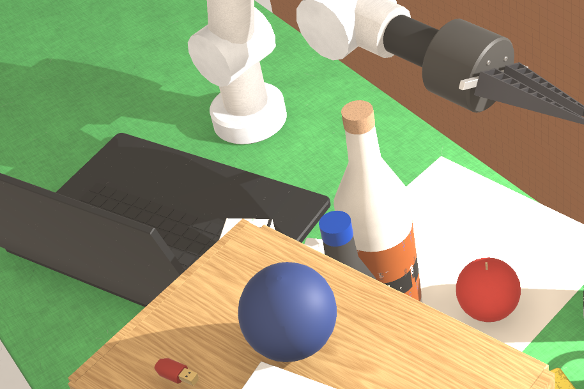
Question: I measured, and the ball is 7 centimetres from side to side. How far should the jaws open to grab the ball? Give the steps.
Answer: Physical span = 7.0 cm (from the question)
There's nothing to calculate: the width is 7.0 cm.
